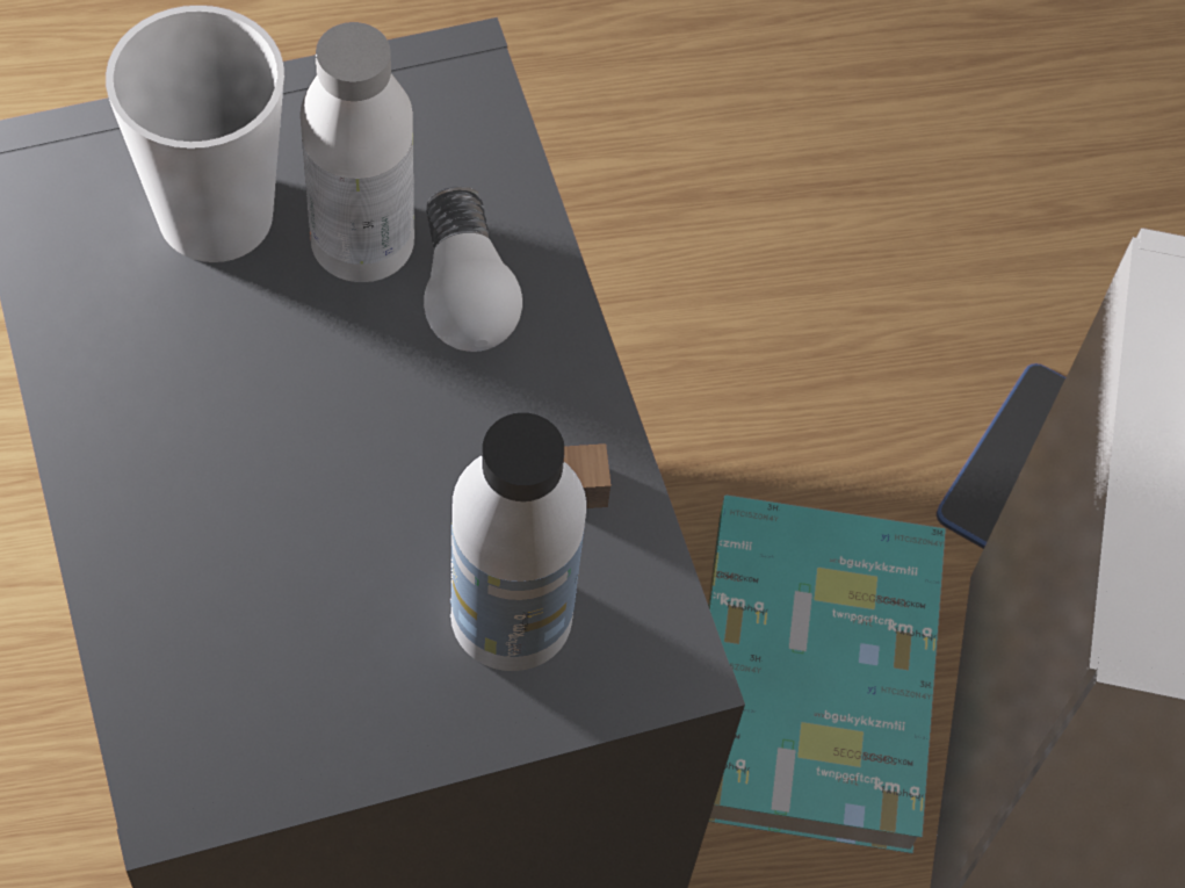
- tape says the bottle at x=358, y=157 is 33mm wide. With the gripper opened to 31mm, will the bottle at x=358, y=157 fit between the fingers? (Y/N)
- N
